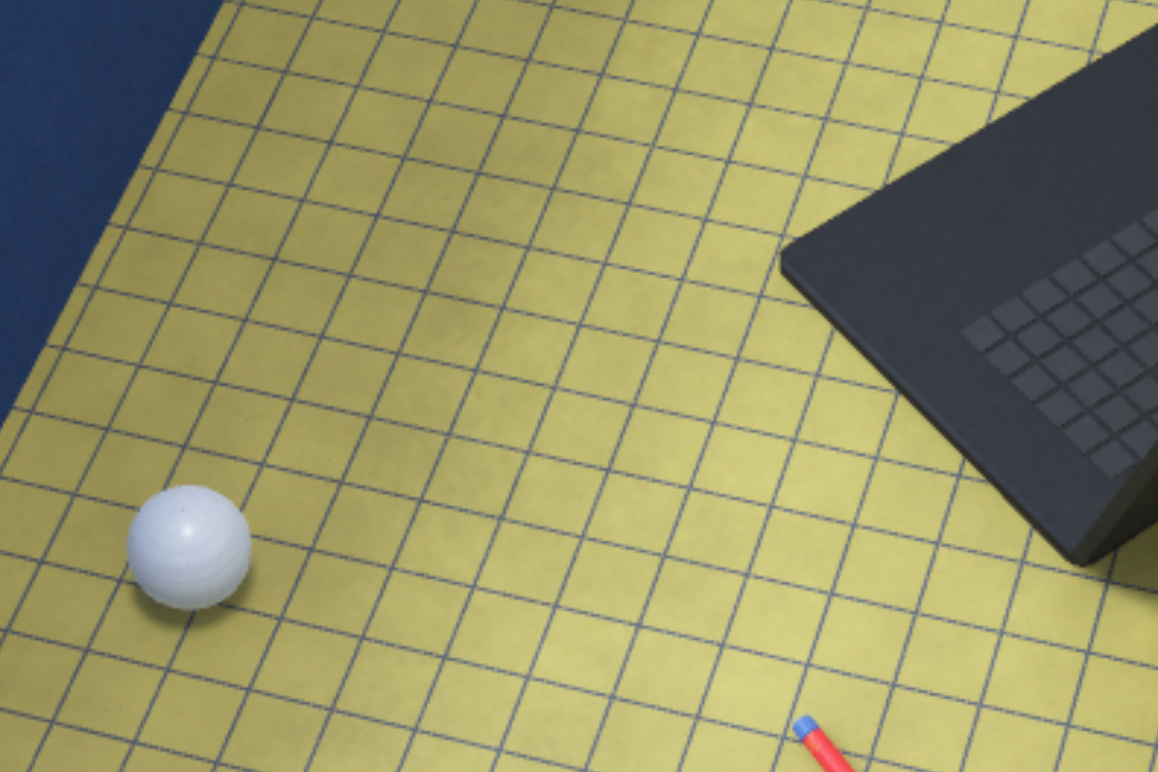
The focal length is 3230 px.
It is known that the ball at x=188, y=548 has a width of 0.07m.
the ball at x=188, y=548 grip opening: 0.07m
